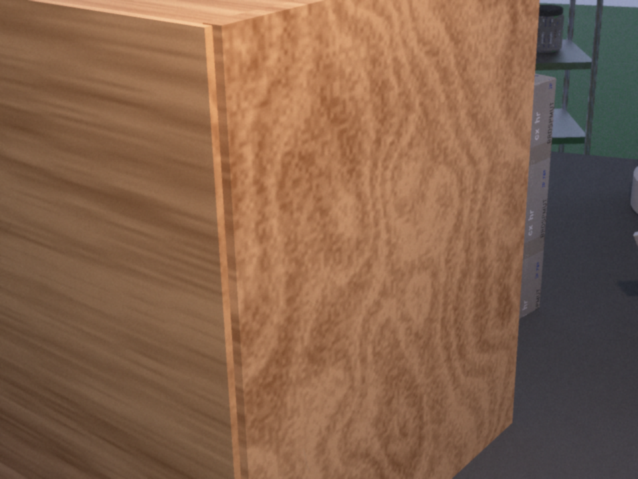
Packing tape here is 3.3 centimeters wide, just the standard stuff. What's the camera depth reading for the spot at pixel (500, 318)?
54.2 centimeters
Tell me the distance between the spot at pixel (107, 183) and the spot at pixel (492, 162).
19.9 centimeters
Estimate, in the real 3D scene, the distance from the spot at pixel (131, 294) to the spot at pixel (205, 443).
6.6 centimeters
